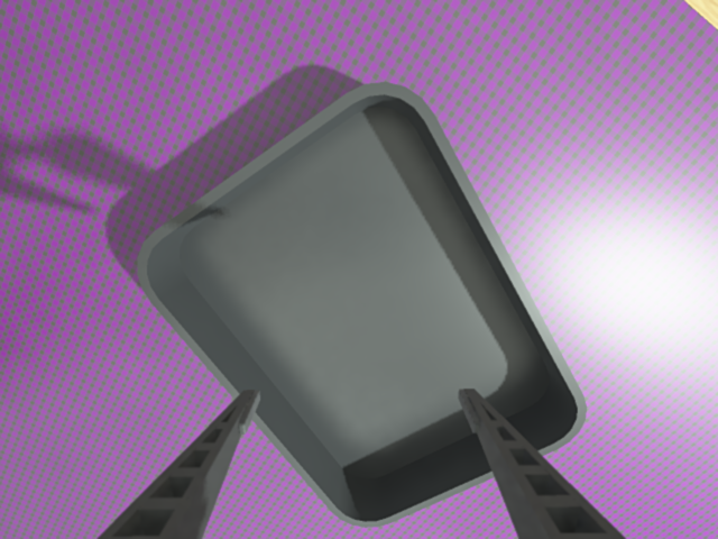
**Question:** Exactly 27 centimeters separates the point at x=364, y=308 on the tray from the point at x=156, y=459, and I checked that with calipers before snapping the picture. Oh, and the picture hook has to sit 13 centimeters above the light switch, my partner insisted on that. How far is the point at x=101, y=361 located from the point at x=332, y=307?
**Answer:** 22.2 centimeters.

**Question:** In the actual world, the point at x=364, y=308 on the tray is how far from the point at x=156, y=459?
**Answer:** 27 centimeters.

